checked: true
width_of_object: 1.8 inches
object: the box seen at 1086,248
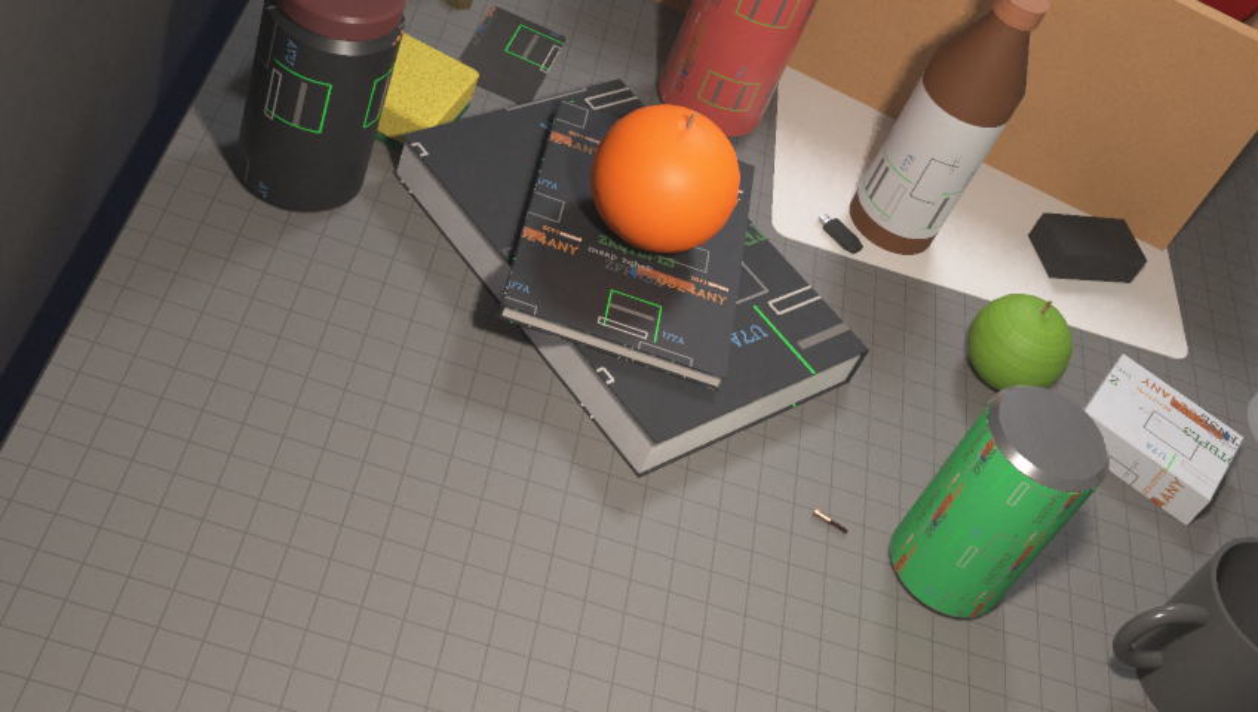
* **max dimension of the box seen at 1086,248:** 3 inches
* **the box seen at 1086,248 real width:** 1.8 inches
